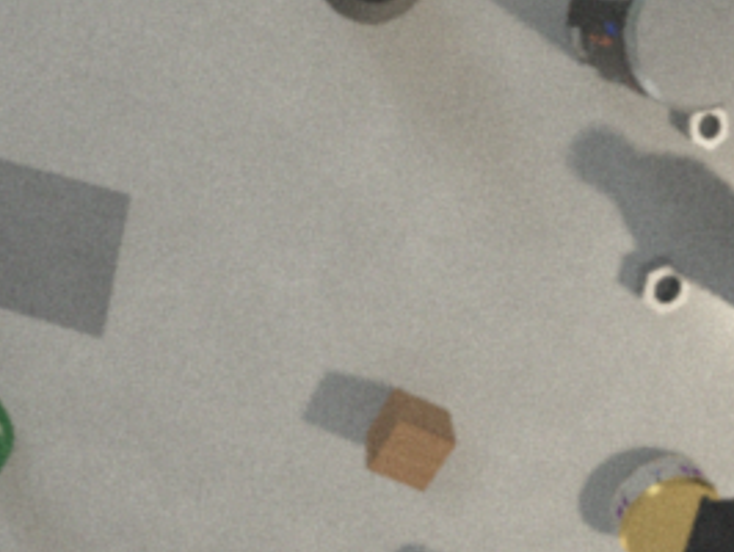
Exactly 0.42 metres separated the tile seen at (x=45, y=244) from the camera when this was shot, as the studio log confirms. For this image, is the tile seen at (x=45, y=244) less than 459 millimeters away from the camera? Yes
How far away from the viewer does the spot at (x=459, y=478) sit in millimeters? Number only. 489
